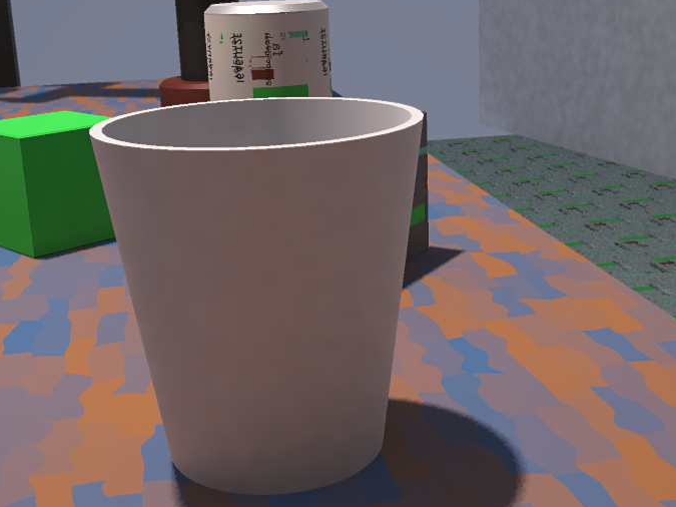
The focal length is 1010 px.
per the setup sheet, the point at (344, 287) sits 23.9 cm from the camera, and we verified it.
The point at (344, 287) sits 23.9 cm from the camera.
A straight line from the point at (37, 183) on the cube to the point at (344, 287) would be 26.9 cm long.
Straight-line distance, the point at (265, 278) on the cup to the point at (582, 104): 441.4 cm.
